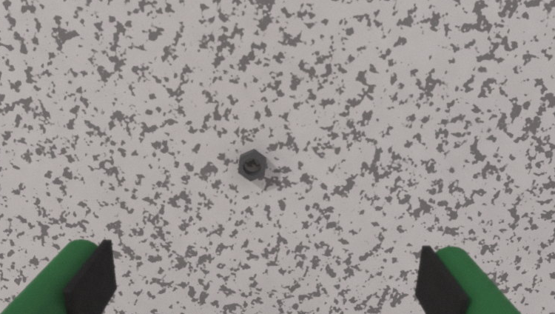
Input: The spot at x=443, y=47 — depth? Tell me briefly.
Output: Depth: 183 millimetres.
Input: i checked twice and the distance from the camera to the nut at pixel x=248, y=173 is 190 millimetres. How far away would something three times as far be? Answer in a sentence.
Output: Going by the figure you gave, it's 570 millimetres.
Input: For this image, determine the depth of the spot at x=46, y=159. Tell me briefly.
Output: 191 millimetres.
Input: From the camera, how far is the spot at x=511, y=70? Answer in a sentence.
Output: It's 186 millimetres away.
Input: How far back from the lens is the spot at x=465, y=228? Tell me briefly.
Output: 205 millimetres from the camera.
